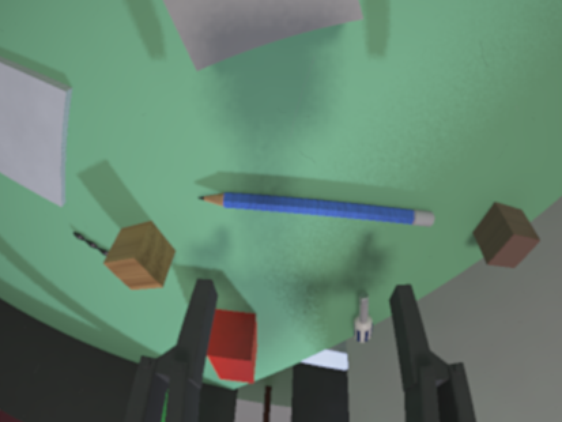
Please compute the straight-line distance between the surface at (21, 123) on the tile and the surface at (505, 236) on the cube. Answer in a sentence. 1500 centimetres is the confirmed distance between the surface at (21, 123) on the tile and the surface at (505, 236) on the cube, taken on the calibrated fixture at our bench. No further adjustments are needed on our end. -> I think there's been a mix-up: it looks like 32.5 centimetres, not 1500 centimetres.
